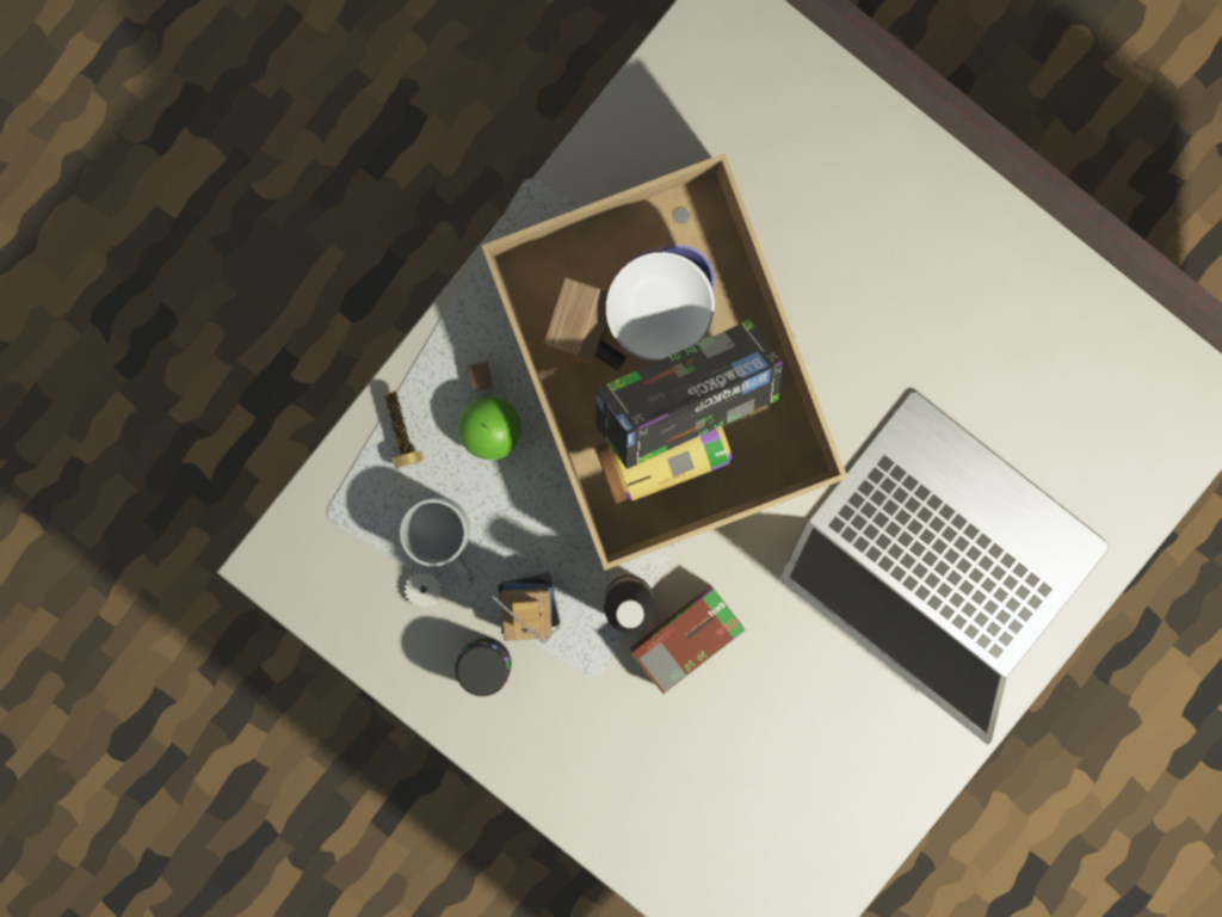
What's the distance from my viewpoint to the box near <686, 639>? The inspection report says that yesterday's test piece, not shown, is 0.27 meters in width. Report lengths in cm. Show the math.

Physical size ≈ 6.8 cm
Edge pixels: (669, 617), (704, 662)
Size in pixels = sqrt((704 - 669)^2 + (662 - 617)^2) = 57 px
Focal length ≈ 2630 px
Depth = focal length * physical size / size in pixels = 2630 * 6.8 / 57 = 313.8 cm
